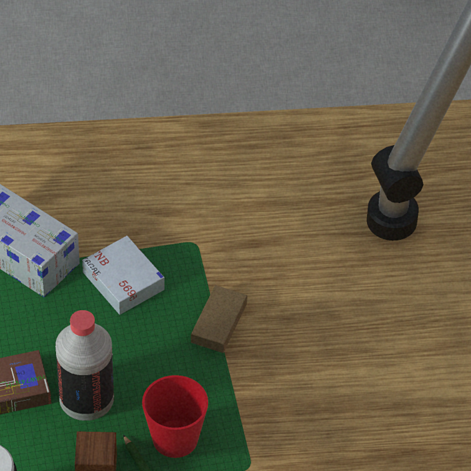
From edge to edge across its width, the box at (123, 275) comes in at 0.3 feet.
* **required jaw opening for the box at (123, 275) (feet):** 0.3
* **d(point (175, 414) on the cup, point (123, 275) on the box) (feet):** 0.7
